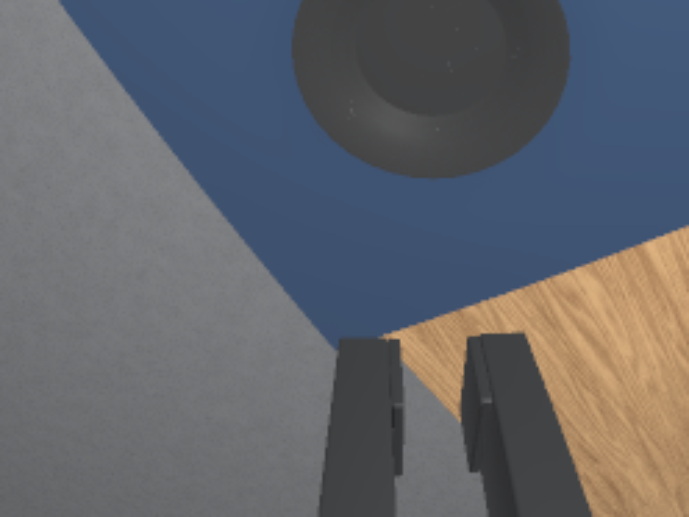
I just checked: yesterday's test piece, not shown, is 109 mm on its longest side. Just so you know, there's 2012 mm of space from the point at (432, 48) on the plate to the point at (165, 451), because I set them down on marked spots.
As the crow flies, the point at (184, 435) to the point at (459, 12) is 1887 mm.
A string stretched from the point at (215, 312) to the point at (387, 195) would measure 1247 mm.
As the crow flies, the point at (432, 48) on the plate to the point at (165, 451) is 2012 mm.
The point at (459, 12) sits 282 mm from the camera.
